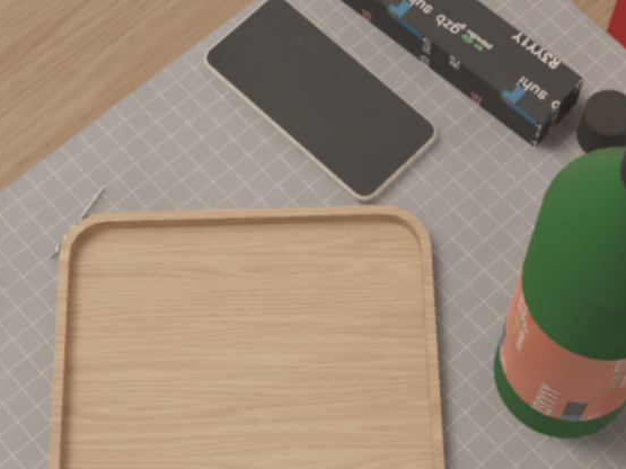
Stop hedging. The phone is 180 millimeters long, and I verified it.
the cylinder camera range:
1108 millimeters.
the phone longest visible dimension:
180 millimeters.
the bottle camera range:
808 millimeters.
